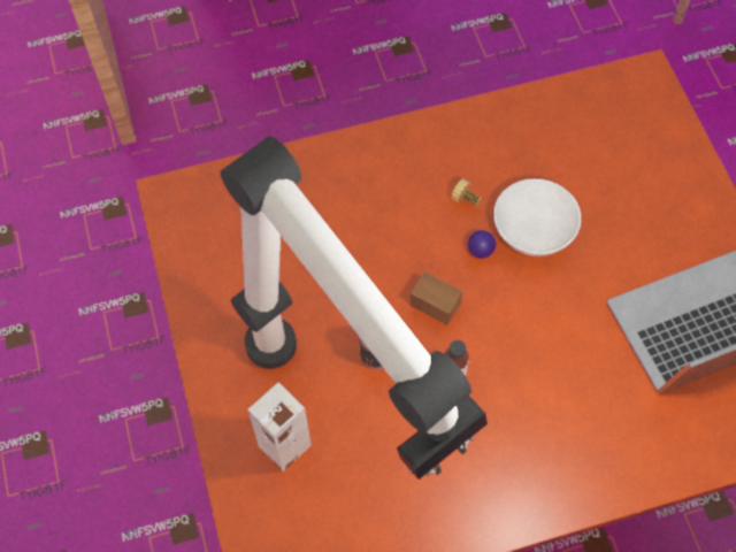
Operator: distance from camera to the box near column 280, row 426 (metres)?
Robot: 1.82
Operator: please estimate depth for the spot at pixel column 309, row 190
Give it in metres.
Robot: 2.26
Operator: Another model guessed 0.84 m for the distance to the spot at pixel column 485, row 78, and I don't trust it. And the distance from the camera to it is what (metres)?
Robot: 3.26
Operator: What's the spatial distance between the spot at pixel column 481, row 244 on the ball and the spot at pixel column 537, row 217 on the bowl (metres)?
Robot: 0.16
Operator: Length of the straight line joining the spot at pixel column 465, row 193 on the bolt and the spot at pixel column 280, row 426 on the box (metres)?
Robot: 0.67
